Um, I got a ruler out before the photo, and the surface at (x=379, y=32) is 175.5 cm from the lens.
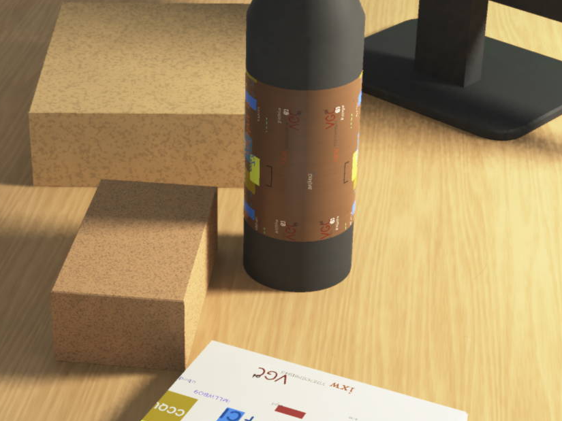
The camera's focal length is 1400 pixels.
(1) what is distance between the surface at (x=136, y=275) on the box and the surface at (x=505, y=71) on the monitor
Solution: ~68.3 cm
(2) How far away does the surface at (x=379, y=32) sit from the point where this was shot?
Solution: 175.5 cm
